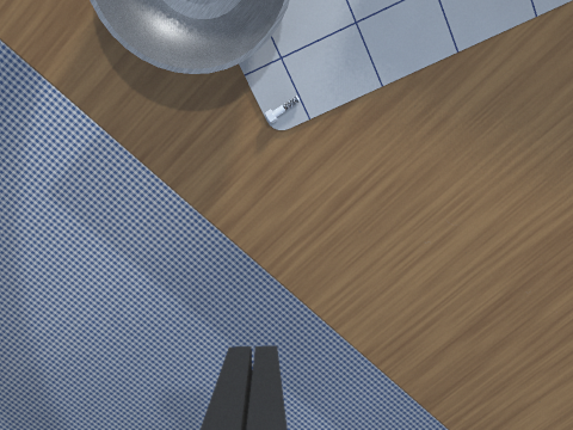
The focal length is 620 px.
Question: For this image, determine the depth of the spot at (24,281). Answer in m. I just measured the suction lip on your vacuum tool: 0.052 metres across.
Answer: 1.368 metres

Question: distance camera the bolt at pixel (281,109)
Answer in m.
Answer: 0.416 metres

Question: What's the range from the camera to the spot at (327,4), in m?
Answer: 0.395 metres

